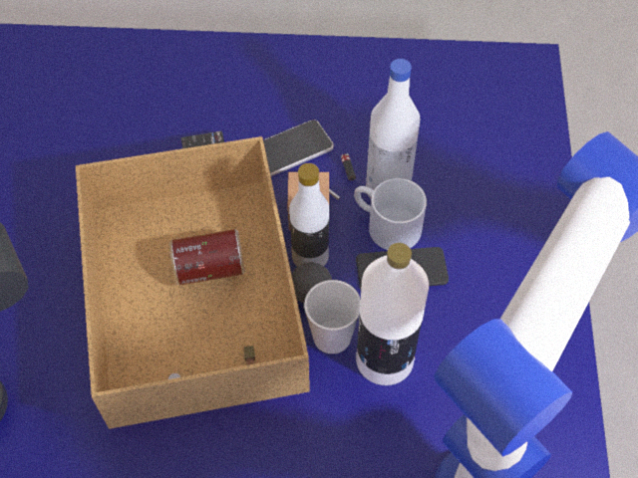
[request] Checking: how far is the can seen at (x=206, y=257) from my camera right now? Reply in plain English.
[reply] 1.42 m from the camera.
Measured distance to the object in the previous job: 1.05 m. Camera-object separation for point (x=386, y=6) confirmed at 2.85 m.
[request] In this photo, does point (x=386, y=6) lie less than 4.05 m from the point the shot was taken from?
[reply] Yes
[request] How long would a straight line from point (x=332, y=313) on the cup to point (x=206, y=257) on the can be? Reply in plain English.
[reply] Straight line: 0.21 m.
